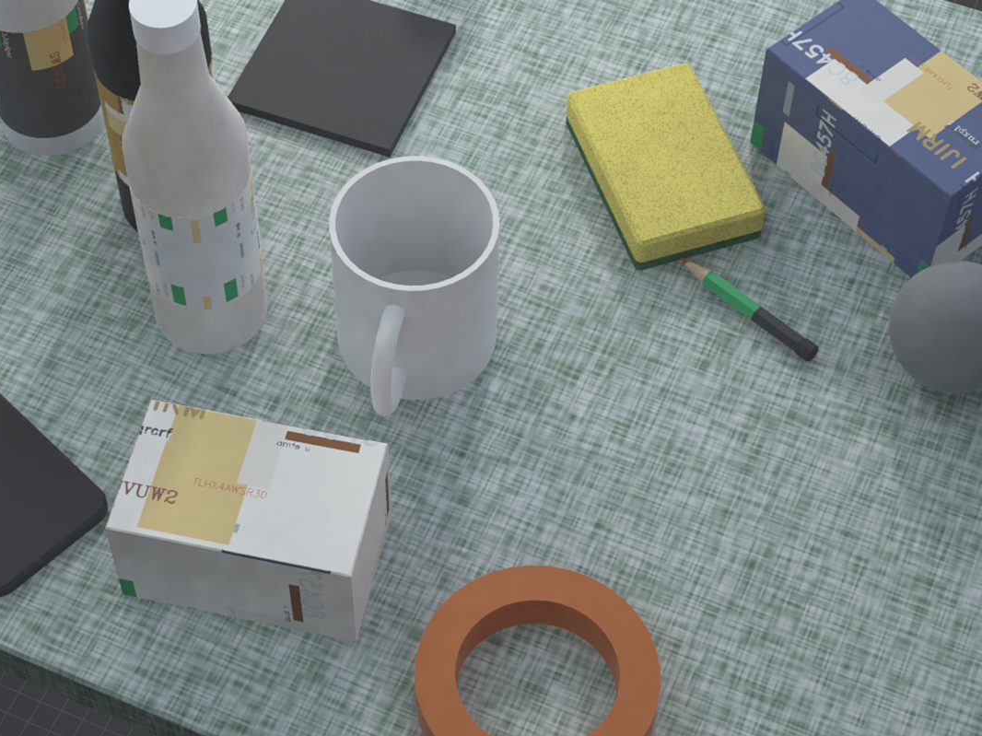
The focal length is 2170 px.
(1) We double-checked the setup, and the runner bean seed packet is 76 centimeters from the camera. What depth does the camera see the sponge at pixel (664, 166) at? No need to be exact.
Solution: ~117 centimeters
